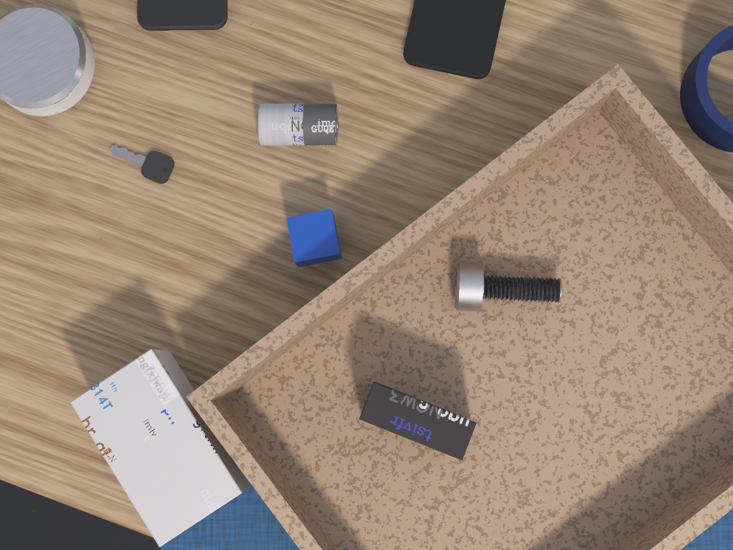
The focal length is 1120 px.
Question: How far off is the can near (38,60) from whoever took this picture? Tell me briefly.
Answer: The distance between the lens and the can near (38,60) is 88.6 cm.

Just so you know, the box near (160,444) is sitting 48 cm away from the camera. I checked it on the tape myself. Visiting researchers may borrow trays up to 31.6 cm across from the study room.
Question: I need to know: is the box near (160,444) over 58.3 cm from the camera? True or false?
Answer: false

